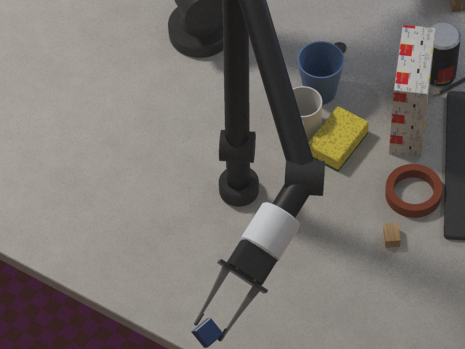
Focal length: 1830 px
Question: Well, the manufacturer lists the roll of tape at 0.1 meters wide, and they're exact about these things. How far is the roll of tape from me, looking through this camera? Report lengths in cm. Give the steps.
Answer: Real size = 10.0 cm (from the question)
Edges: (385, 190), (441, 190)
Size in pixels = 441 - 385 = 56 px
Distance = focal length * real size / size in pixels = 1830 * 10.0 / 56 = 326.8 cm
